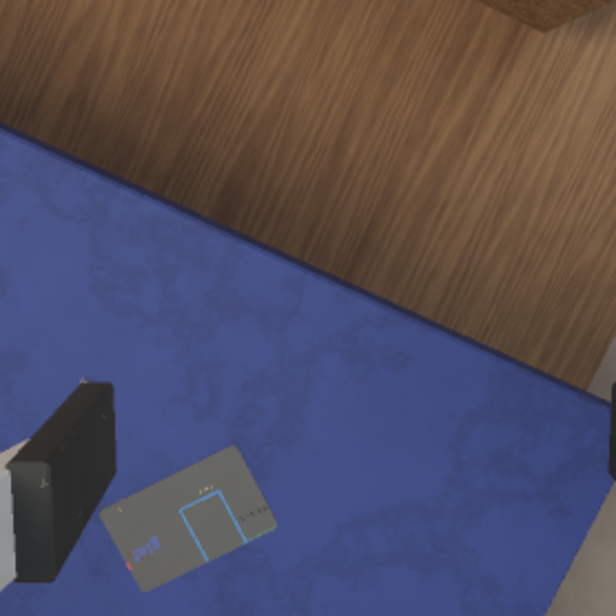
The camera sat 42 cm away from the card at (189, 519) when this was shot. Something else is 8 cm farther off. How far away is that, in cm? 50 cm
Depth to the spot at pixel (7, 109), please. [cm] 98.6 cm
